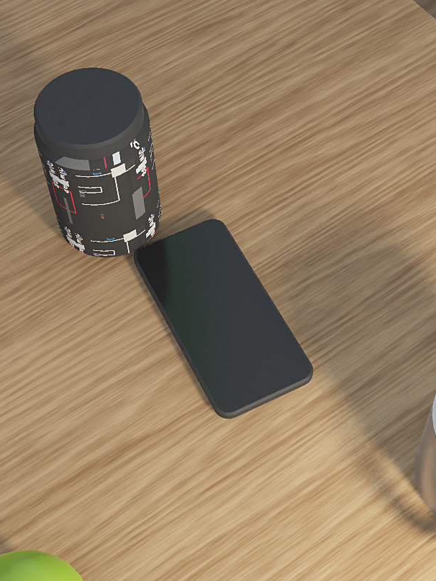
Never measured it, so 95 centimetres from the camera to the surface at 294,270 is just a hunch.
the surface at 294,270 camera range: 76.3 centimetres
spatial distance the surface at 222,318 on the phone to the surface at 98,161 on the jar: 14.5 centimetres
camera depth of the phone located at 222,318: 73.3 centimetres
